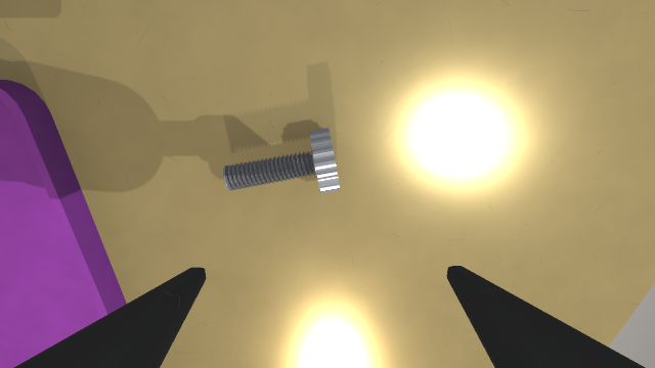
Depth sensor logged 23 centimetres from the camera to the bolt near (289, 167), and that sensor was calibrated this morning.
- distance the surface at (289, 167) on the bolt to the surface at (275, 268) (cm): 10.4
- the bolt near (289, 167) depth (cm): 23
